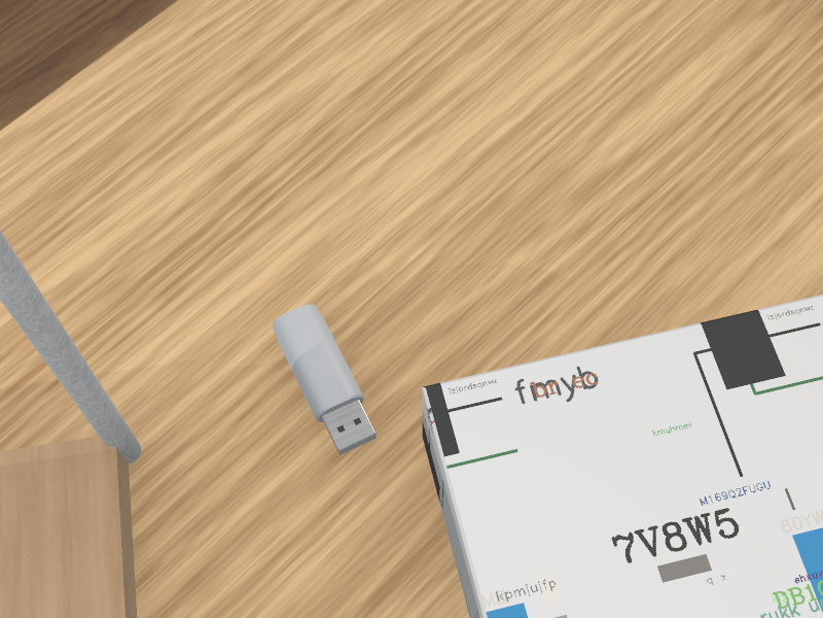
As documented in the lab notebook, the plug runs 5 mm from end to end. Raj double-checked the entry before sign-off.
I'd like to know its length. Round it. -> I think there's been a mix-up: it looks like 5 cm, not 5 mm.
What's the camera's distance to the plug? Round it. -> approx. 35 cm
